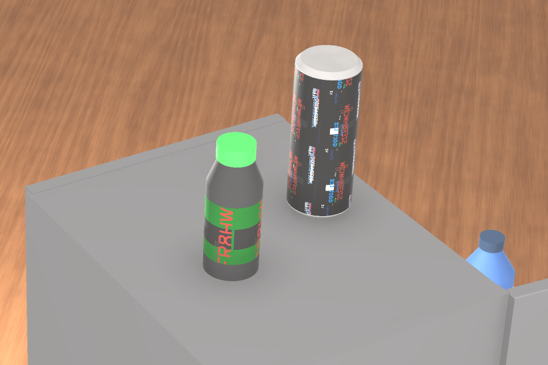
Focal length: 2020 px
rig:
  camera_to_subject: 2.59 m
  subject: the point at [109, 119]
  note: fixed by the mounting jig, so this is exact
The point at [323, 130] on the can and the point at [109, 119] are 1.19 m apart.
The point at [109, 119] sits 2.59 m from the camera.
